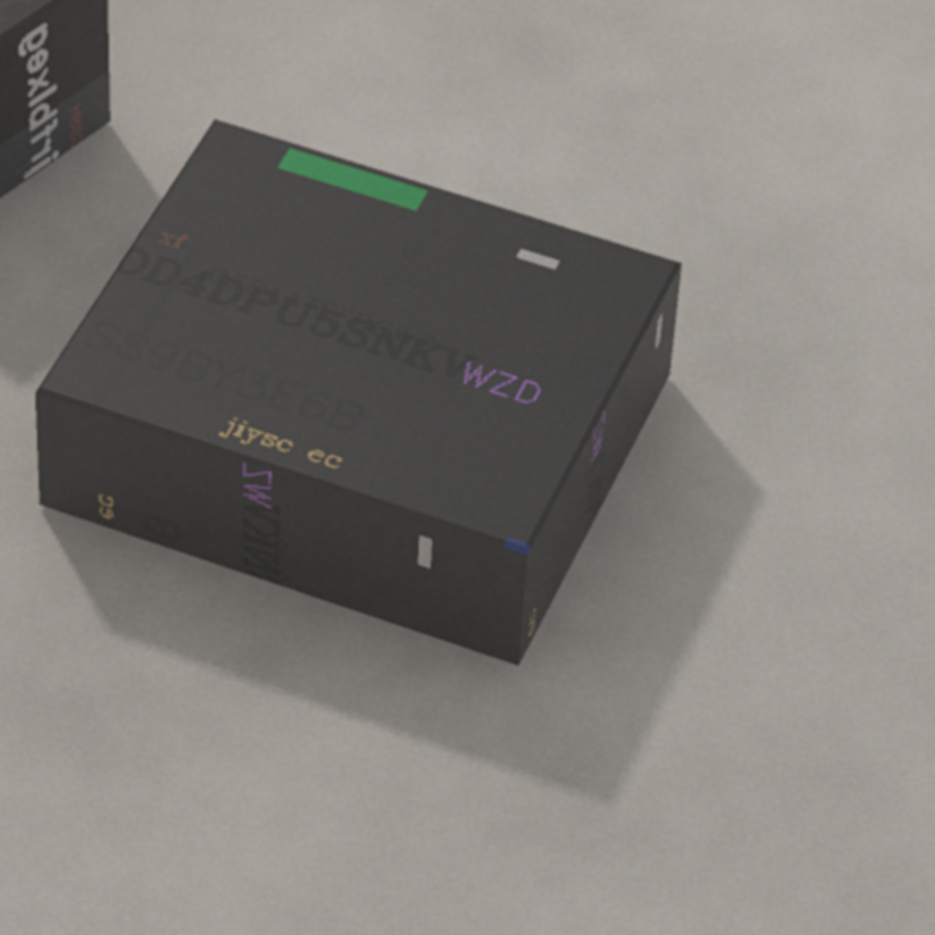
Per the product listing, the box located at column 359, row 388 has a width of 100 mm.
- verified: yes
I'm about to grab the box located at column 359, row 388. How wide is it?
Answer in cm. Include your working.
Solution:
Real span ≈ 10.0 cm (given)
Answer: 10.0 cm
